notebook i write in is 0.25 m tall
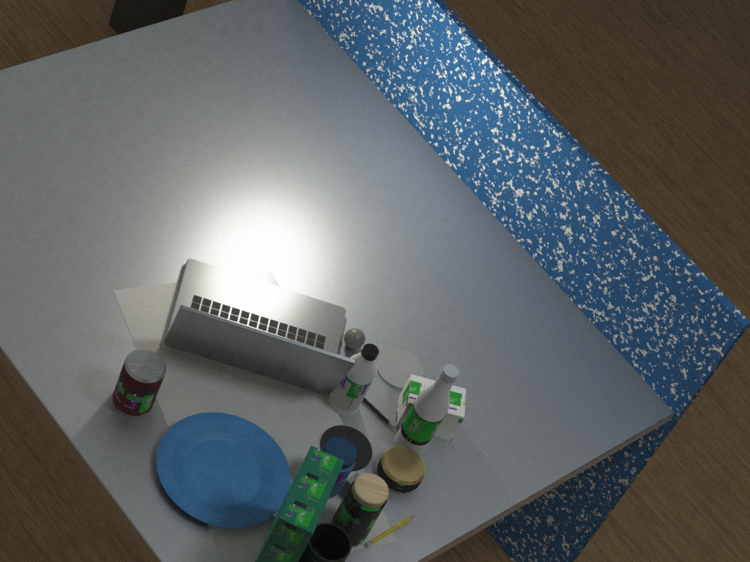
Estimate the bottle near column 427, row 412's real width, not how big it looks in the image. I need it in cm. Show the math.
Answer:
Distance ≈ 335.7 cm
Endpoints: (415, 400), (443, 416)
Size in pixels = √((443 - 415)² + (416 - 400)²) = 32 px
Focal length ≈ 1860 px
Actual size = distance · size in pixels / focal length = 335.7 · 32 / 1860 = 5.8 cm
